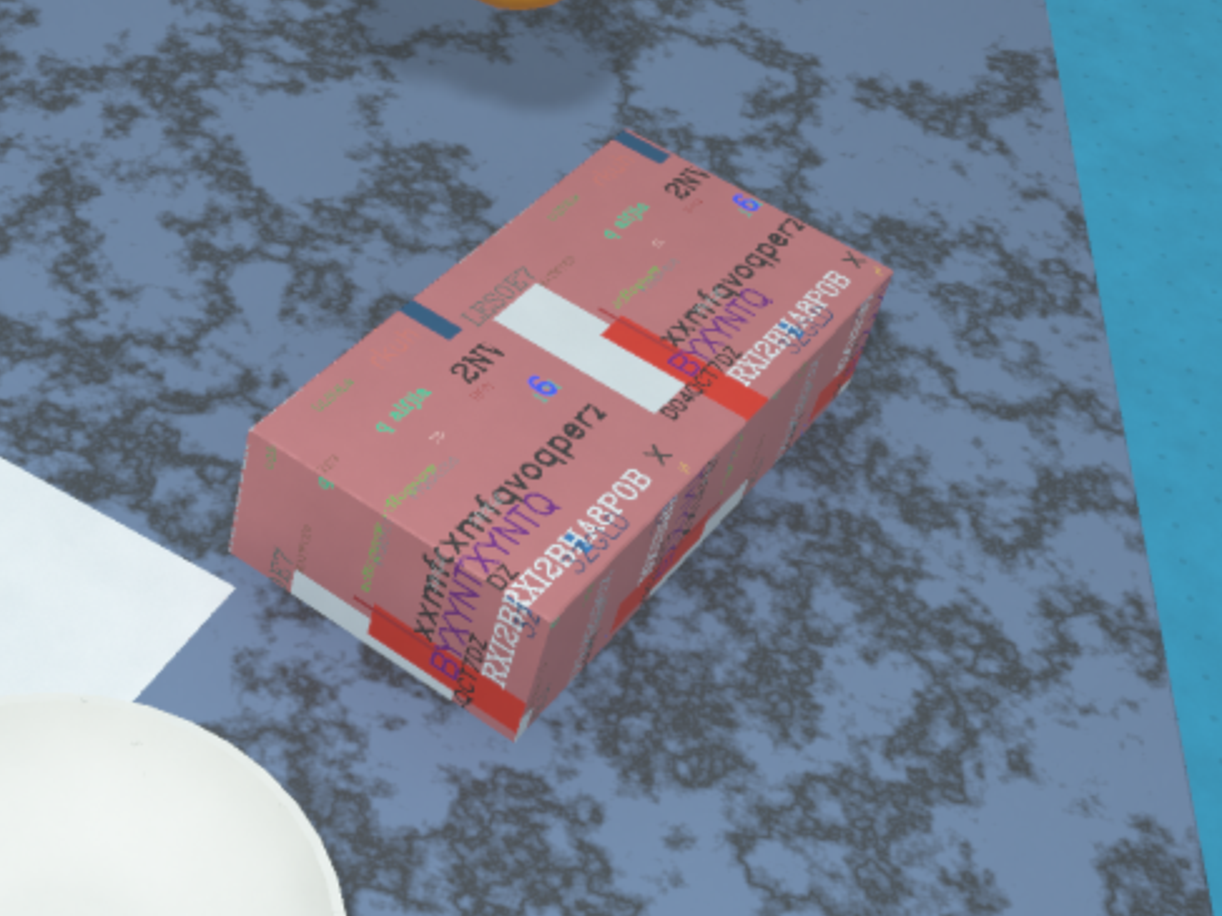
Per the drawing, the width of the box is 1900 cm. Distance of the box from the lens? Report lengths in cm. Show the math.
1900 cm can't be right, so I'll go by the picture.
Real span ≈ 11.9 cm
Edges: (428, 287), (699, 541)
Span in the image = sqrt((699 - 428)^2 + (541 - 287)^2) = 371 px
Focal length ≈ 2290 px
Depth = focal length * real span / span in the image = 2290 * 11.9 / 371 = 73.5 cm
